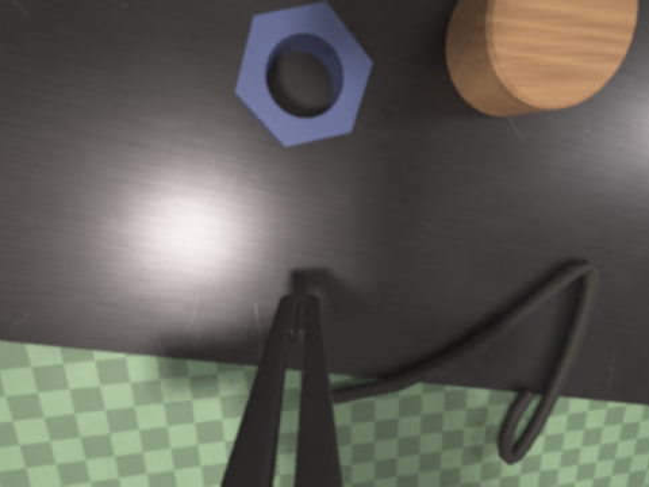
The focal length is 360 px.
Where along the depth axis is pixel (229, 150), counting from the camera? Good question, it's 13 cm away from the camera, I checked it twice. 13 cm
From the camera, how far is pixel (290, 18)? 10.5 cm
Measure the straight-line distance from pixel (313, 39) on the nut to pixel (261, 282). 8.7 cm
